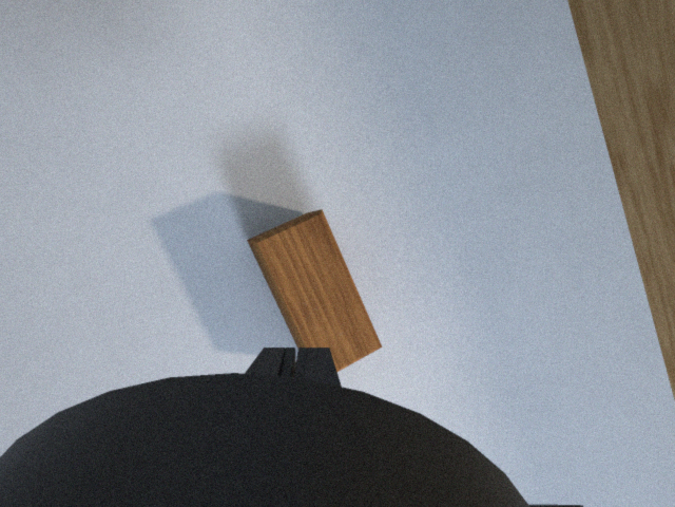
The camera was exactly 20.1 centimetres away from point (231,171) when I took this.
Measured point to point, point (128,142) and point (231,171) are 4.5 centimetres apart.
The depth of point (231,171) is 20.1 centimetres.
